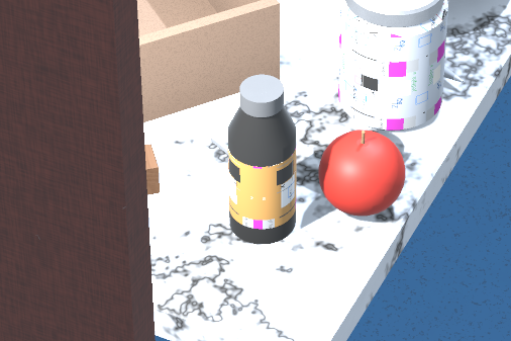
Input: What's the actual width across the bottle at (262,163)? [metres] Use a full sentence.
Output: The width across the bottle at (262,163) works out to 0.05 metres.
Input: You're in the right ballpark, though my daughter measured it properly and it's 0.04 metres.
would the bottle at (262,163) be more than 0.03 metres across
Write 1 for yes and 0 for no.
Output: 1
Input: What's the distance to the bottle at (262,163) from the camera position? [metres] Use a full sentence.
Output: The distance from the camera to the bottle at (262,163) is 1.2 metres.
